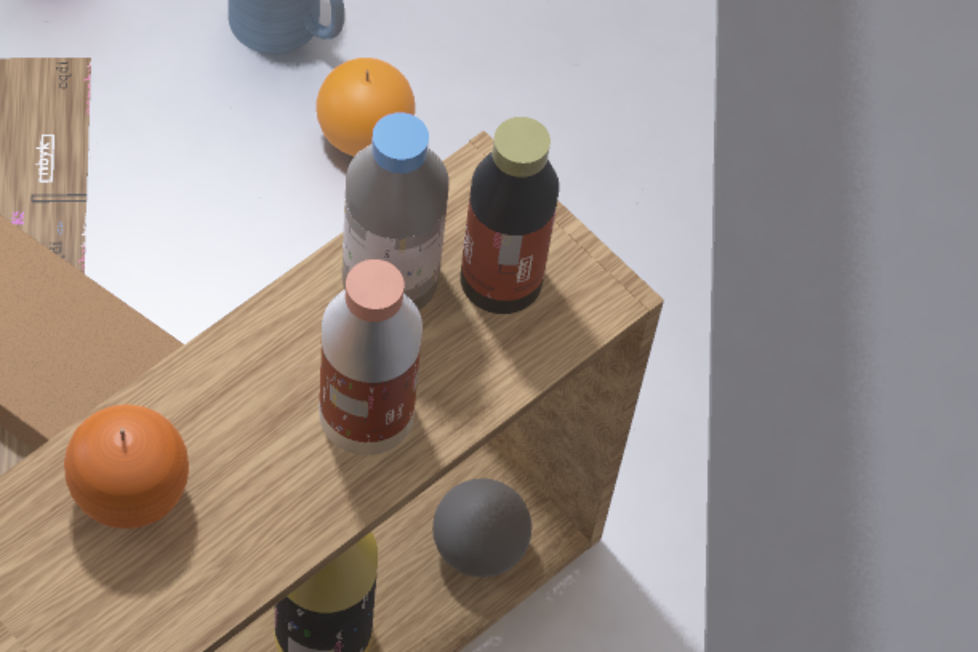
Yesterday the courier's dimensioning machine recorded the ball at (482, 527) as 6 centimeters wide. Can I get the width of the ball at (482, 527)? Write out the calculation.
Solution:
True span ~ 6.0 cm, as given
So the width is 6.0 cm.
